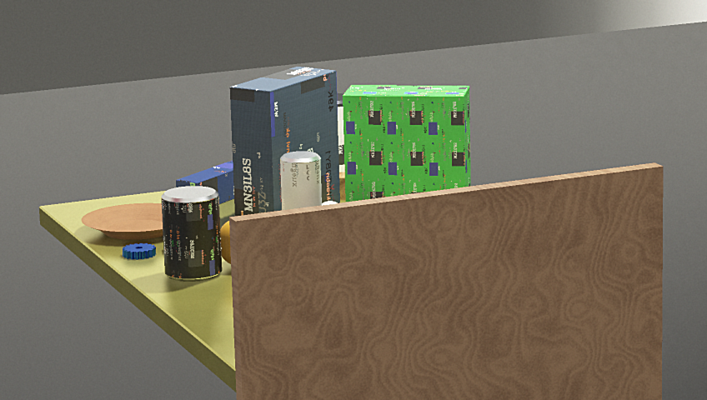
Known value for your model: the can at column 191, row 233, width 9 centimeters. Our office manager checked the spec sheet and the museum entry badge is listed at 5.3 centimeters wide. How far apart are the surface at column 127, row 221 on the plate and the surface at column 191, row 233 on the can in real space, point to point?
40 centimeters
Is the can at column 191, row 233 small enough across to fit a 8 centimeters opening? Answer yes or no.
no
